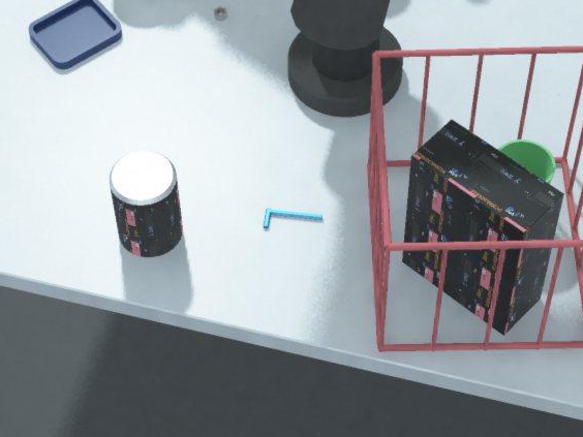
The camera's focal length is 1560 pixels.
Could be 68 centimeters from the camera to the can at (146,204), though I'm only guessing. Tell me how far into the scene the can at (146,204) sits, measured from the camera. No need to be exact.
167 centimeters
